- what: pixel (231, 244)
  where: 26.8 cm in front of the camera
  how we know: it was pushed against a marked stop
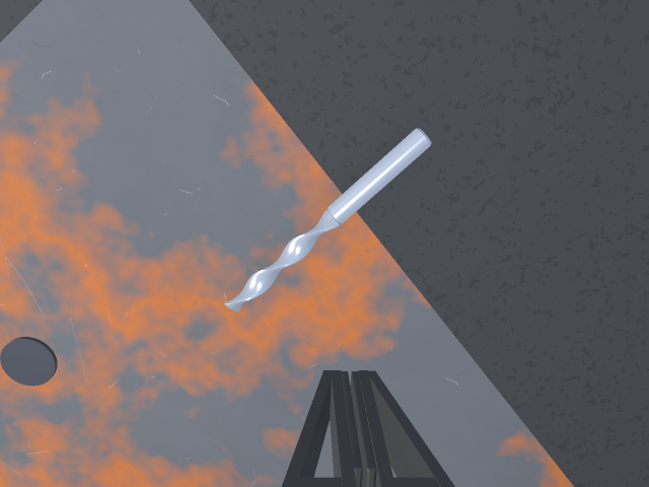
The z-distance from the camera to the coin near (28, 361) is 28.5 cm.
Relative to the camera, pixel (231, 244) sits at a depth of 26.8 cm.
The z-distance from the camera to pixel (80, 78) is 24 cm.
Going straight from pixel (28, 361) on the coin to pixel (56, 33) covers 18.2 cm.
